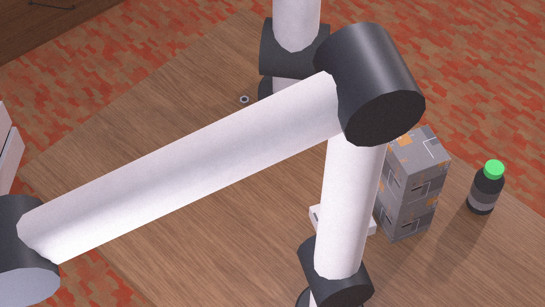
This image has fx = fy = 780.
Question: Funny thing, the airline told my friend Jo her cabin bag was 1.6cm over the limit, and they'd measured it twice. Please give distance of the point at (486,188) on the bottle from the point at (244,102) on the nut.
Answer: approximately 45.9cm

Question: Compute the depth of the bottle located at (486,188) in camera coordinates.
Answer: approximately 124cm

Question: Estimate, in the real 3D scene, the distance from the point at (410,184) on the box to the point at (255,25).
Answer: approximately 56.9cm

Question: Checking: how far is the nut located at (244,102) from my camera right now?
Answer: approximately 143.1cm

